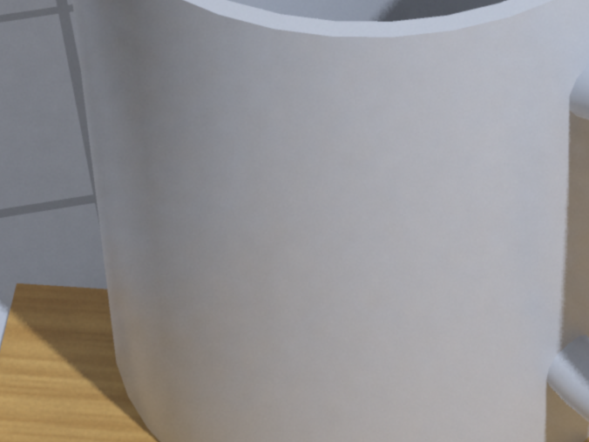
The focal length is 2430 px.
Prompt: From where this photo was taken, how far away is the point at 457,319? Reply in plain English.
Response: 36 cm or so.

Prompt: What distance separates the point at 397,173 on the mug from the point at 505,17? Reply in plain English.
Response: Estimated: 3 cm.

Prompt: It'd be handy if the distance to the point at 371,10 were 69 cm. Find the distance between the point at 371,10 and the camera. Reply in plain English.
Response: Maybe 44 cm.

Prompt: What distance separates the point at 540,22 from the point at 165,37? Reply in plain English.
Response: Straight line: 5 cm.

